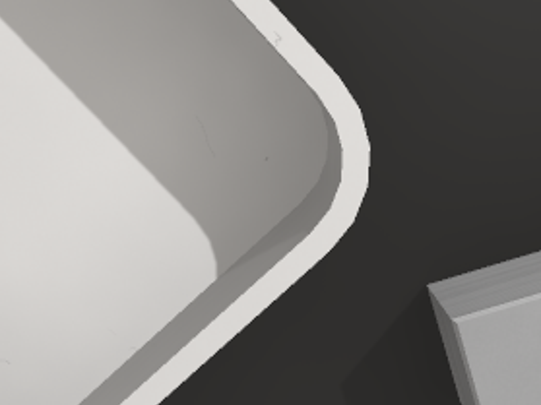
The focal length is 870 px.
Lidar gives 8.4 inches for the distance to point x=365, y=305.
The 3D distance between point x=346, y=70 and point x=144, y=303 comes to 2.9 inches.
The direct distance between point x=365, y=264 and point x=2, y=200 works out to 3.5 inches.
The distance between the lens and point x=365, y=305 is 8.4 inches.
